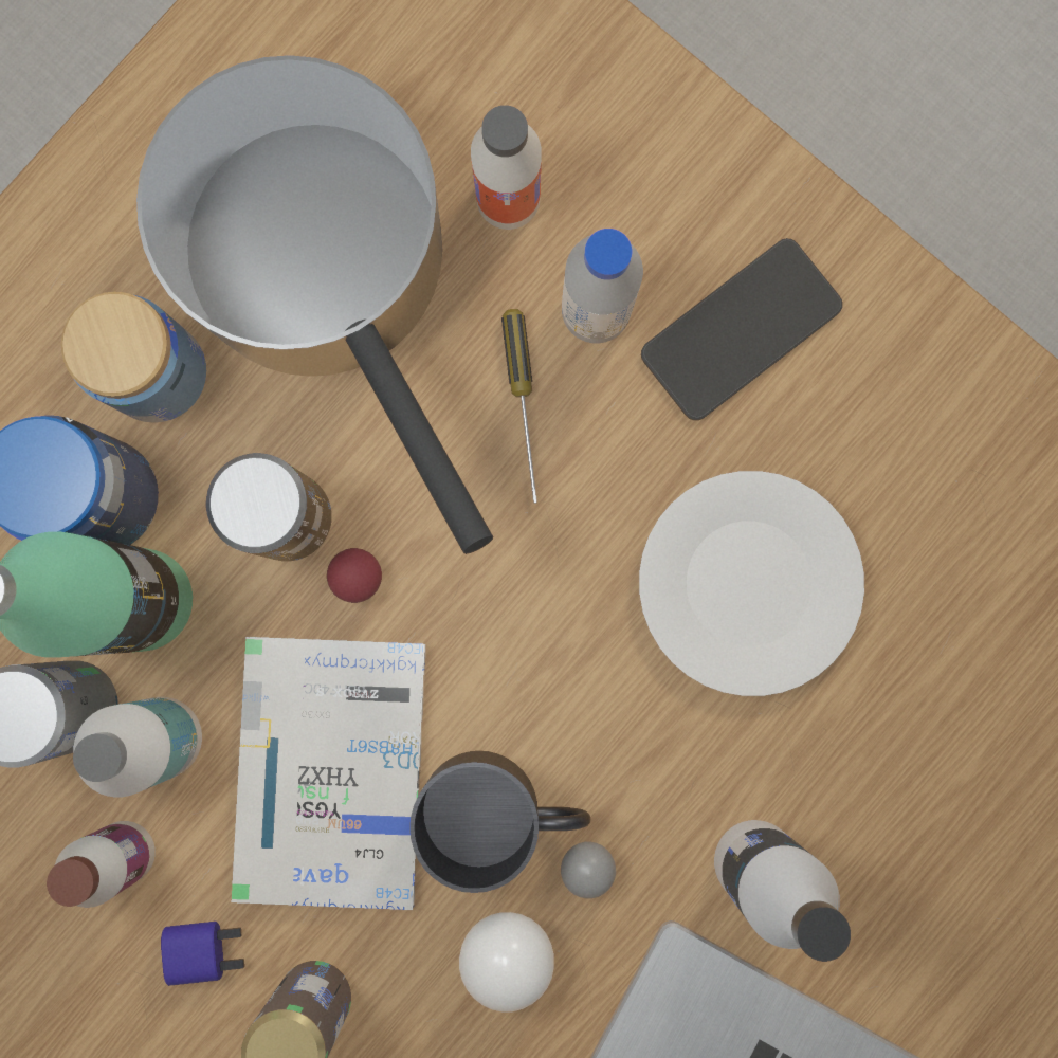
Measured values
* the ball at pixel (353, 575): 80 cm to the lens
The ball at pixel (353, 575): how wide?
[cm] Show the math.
Distance from the camera ≈ 80.0 cm (as stated)
Endpoints: (327, 575), (381, 575)
Apparent size = 381 - 327 = 54 px
Focal length ≈ 1350 px
Actual size = distance from the camera * apparent size / focal length = 80.0 * 54 / 1350 = 3.2 cm
